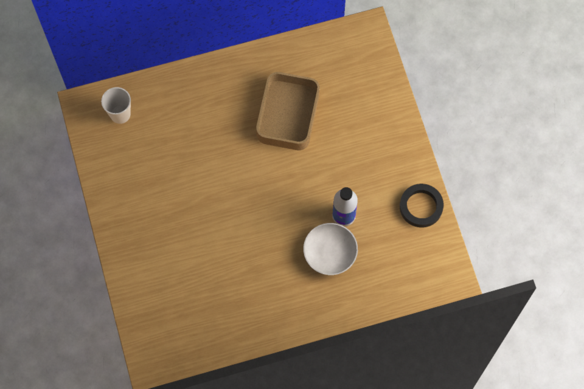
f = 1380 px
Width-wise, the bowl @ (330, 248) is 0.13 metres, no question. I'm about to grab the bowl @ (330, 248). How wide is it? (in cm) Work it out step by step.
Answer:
True span = 13.0 cm (given)
So the width is 13.0 cm.
